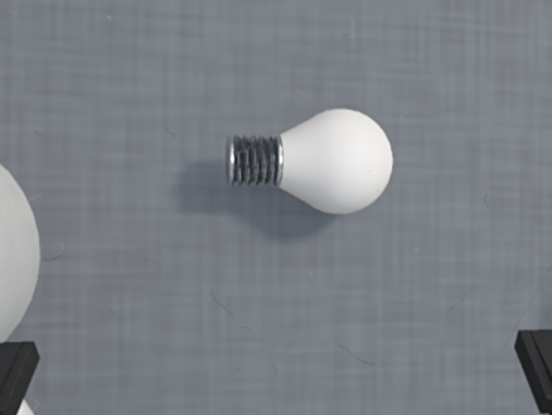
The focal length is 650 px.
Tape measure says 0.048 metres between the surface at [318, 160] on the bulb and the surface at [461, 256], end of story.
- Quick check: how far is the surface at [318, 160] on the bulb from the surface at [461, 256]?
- 0.048 metres
